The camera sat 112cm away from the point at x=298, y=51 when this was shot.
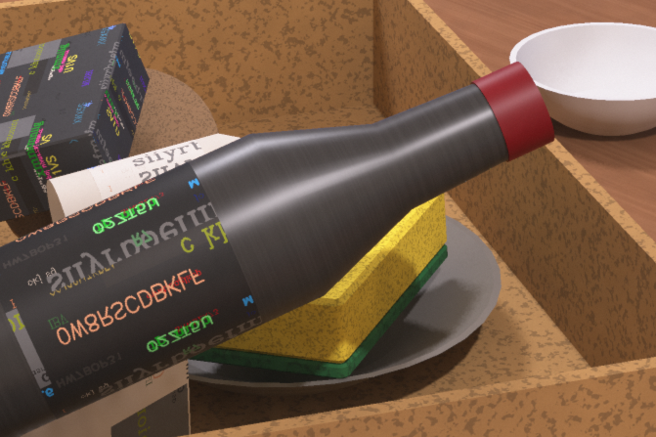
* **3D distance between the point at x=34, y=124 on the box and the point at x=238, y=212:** 17cm
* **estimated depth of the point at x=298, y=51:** 112cm
